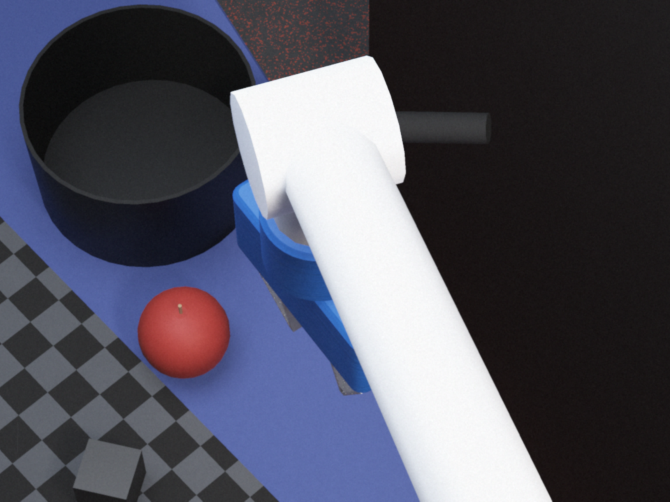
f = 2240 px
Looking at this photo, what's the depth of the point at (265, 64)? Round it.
2.8 m
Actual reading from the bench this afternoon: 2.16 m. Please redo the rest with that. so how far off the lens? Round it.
2.16 m
